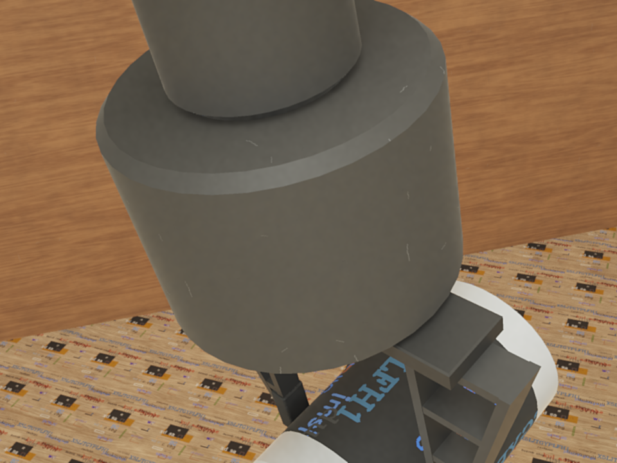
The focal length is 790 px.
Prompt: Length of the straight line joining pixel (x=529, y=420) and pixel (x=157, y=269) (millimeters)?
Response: It's about 172 millimetres.

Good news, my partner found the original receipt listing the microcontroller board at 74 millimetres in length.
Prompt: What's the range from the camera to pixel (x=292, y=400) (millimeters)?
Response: Depth: 299 millimetres.

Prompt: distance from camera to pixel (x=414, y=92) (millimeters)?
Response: Close to 164 millimetres.

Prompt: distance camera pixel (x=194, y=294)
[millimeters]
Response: That's 183 millimetres.

